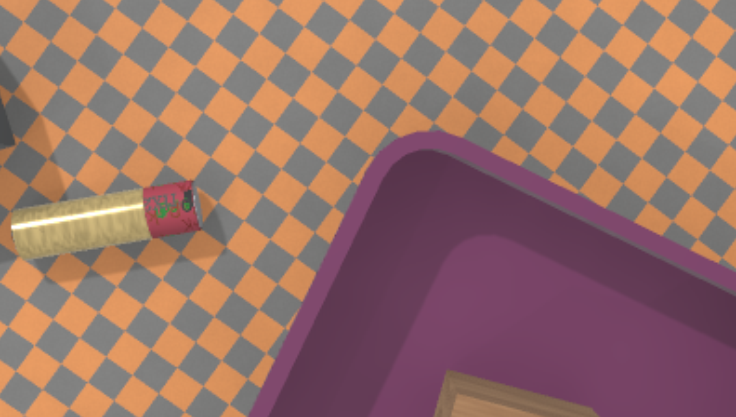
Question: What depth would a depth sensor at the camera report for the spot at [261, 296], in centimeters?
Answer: 40cm

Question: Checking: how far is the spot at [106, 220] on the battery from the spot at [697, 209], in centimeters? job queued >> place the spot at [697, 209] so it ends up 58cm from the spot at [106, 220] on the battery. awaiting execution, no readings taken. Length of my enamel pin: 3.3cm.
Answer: 17cm

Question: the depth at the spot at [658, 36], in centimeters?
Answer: 40cm

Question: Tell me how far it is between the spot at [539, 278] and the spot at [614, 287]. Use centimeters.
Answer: 2cm

